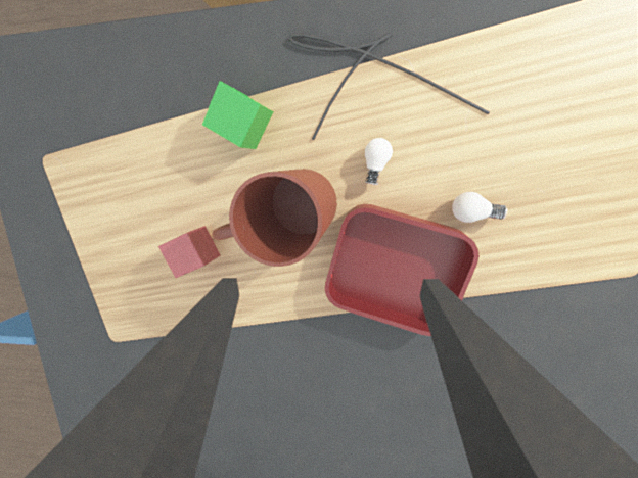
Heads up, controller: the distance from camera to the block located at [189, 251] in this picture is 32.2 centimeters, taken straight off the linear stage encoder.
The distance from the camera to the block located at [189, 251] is 32.2 centimeters.
